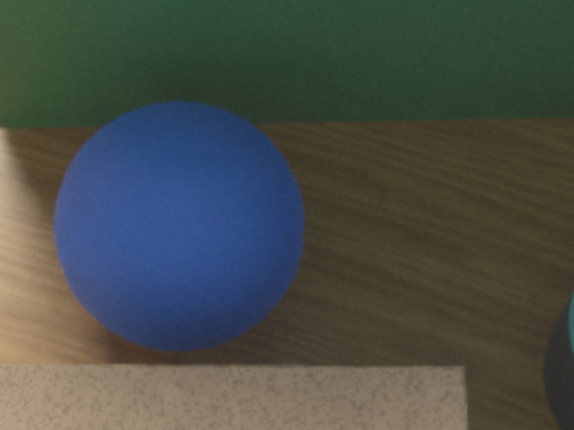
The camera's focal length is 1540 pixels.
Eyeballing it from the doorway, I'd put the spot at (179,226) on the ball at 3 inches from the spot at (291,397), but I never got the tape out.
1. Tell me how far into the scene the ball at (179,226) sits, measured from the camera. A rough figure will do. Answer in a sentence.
Its depth is about 15 inches.
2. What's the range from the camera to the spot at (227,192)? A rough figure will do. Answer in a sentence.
It's 15 inches away.
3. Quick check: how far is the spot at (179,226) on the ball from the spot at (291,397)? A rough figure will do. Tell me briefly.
Around 2 inches.
